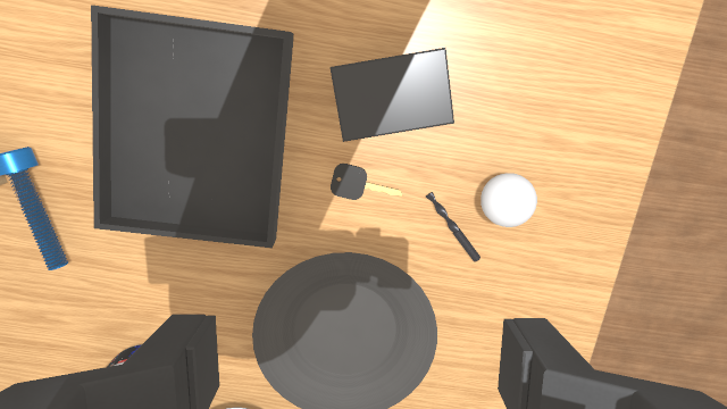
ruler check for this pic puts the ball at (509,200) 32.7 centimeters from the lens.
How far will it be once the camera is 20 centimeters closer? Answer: 12.7 centimeters
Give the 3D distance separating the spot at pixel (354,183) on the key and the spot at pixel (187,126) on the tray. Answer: 12.2 centimeters
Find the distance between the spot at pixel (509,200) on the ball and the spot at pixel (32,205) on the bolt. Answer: 32.1 centimeters
